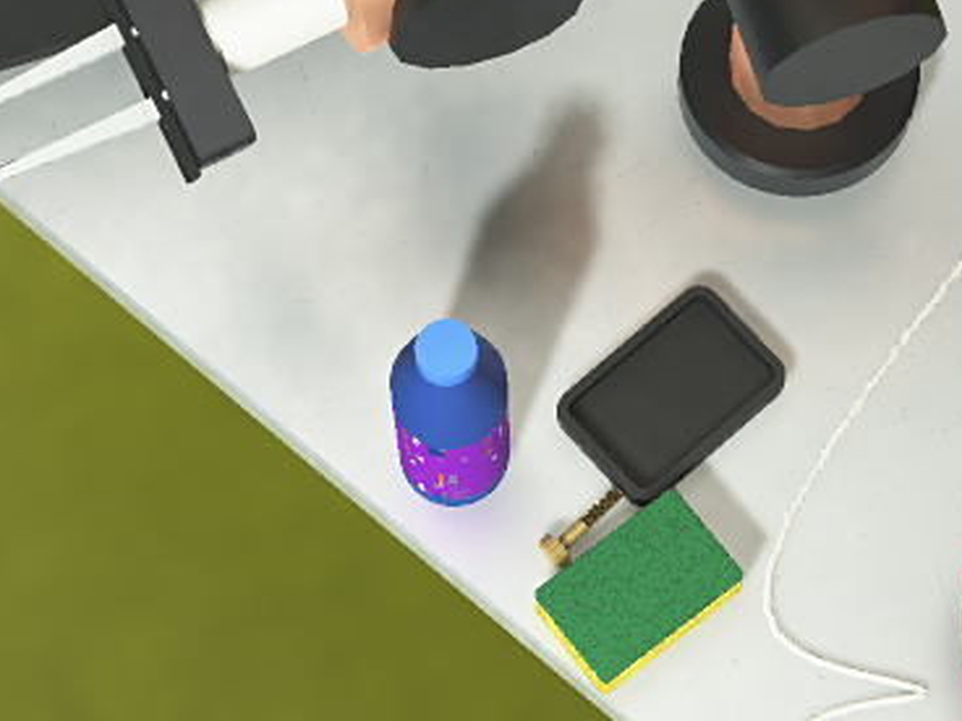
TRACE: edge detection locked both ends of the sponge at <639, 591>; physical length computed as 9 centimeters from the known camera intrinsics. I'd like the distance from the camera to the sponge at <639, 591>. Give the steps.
Physical span ≈ 9.0 cm (as stated)
Opposite edges: (566, 646), (710, 534)
Span in the image = √((710 - 566)² + (646 - 534)²) = 182 px
Focal length ≈ 3310 px
Depth = focal length × physical span / span in the image = 3310 × 9.0 / 182 = 163.7 cm
